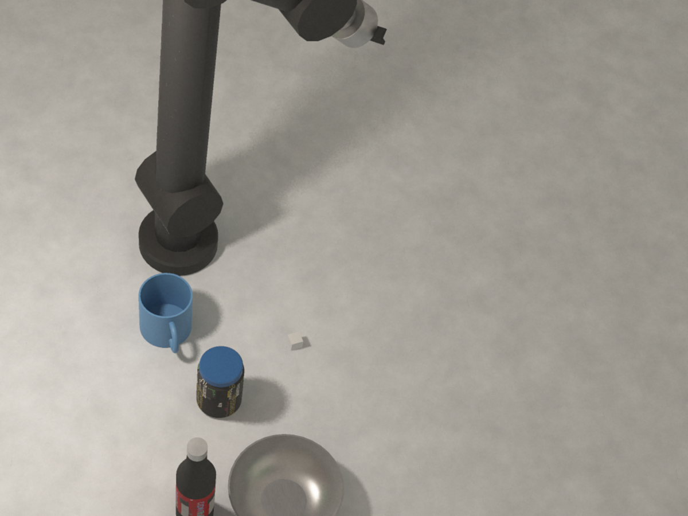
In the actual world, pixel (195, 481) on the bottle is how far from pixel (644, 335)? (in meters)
0.9 m
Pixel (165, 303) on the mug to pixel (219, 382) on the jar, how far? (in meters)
0.26 m
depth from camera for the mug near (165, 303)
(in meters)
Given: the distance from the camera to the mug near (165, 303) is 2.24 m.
2.24 m
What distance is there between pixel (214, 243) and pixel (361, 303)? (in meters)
0.28 m
